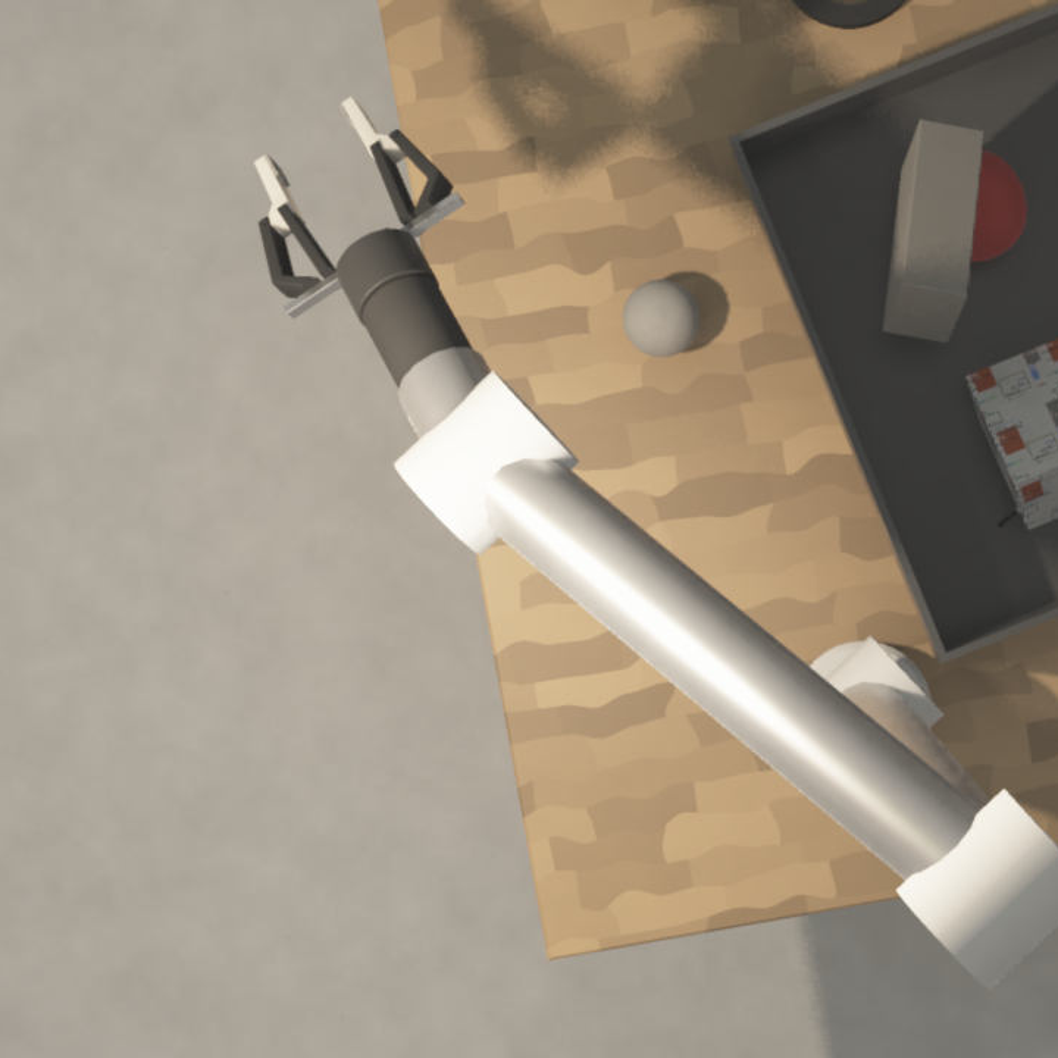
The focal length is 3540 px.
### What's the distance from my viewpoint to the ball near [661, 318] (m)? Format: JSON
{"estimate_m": 2.56}

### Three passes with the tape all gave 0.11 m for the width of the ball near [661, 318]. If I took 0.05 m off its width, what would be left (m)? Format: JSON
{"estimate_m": 0.06}

